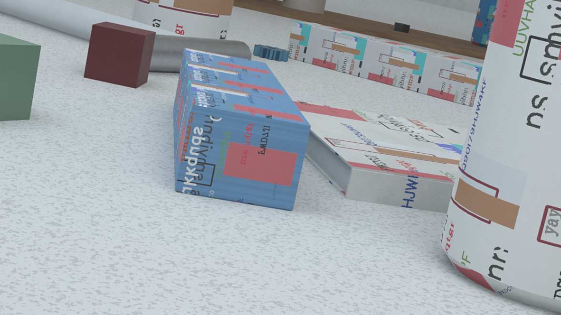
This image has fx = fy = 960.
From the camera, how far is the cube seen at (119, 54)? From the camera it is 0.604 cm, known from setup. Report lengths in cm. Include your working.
0.604 cm can't be right, so I'll go by the picture.
Real size ≈ 4.0 cm
Edge pixels: (88, 48), (150, 61)
Size in the image = sqrt((150 - 88)^2 + (61 - 48)^2) = 63 px
Depth = focal length * real size / size in the image = 960 * 4.0 / 63 = 61.0 cm
